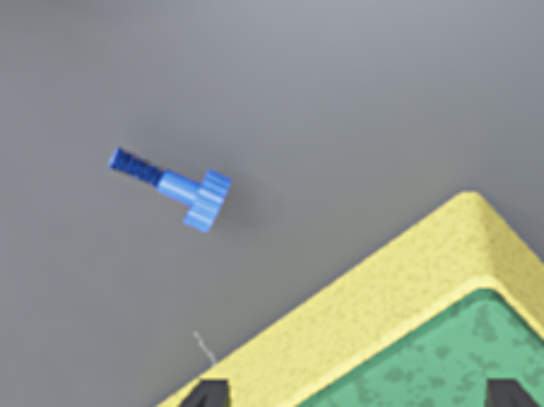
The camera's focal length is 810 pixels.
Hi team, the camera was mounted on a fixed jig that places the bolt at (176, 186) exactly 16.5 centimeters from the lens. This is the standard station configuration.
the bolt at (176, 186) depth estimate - 16.5 centimeters
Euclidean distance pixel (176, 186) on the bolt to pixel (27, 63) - 3.8 centimeters
